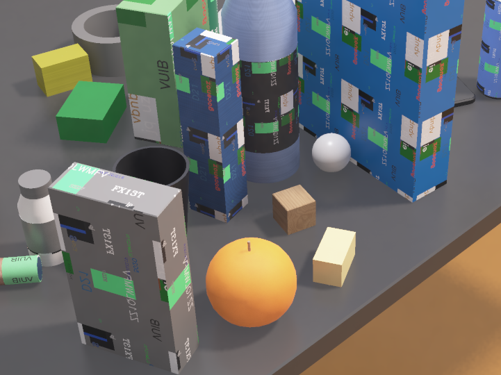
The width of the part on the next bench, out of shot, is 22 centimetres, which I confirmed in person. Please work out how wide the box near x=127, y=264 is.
10.8 centimetres
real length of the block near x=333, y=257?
5.7 centimetres
